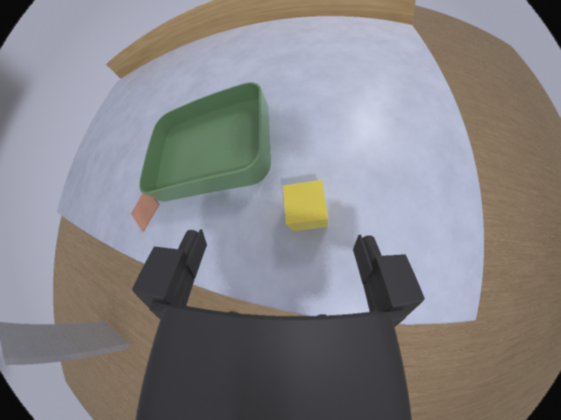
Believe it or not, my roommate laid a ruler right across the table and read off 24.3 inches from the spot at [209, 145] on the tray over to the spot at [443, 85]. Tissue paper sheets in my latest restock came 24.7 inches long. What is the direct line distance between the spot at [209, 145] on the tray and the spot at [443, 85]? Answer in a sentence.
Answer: It comes to 24.3 inches.
